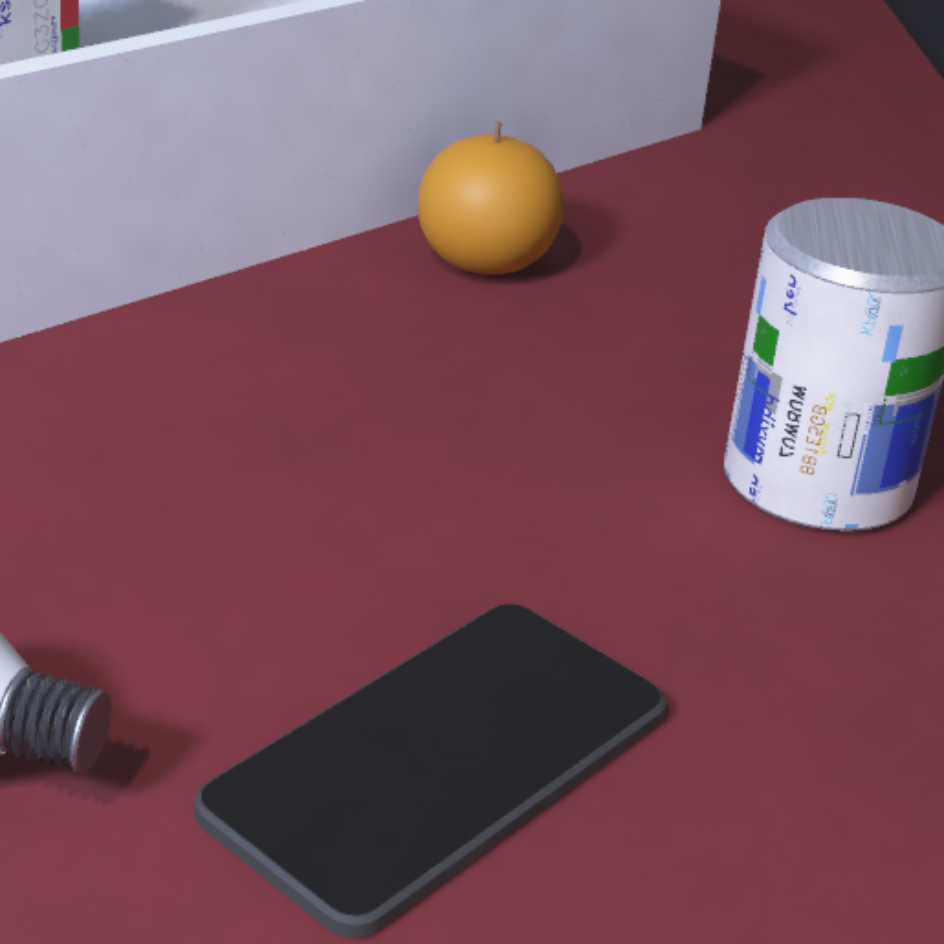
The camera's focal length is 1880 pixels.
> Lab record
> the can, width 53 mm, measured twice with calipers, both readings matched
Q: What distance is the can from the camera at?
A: 502 mm
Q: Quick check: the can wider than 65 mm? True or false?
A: False
